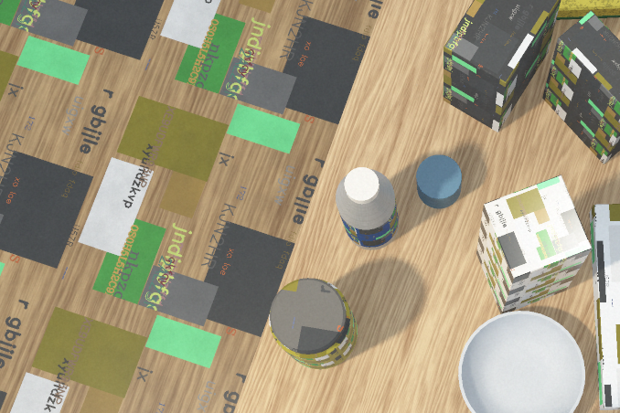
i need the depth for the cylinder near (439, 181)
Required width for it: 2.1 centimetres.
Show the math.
Real size ≈ 4.3 cm
Edge pixels: (417, 181), (461, 181)
Size in pixels = 461 - 417 = 44 px
Focal length ≈ 1260 px
Depth = focal length * real size / size in pixels = 1260 * 4.3 / 44 = 123.1 cm
